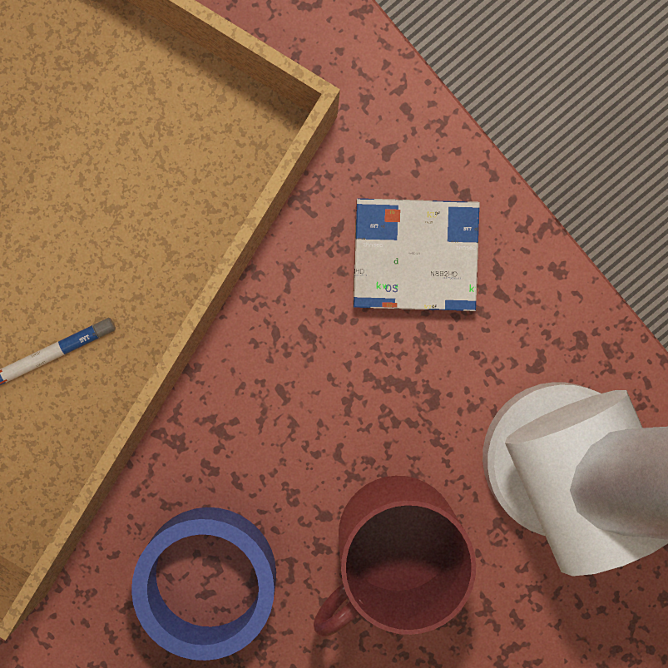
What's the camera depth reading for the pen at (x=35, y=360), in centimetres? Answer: 88.8 cm
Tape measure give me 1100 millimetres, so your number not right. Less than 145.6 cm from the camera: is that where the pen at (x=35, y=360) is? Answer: Yes
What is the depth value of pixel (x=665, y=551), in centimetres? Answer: 112.9 cm
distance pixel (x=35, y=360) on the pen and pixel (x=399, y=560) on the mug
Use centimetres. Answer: 36.5 cm
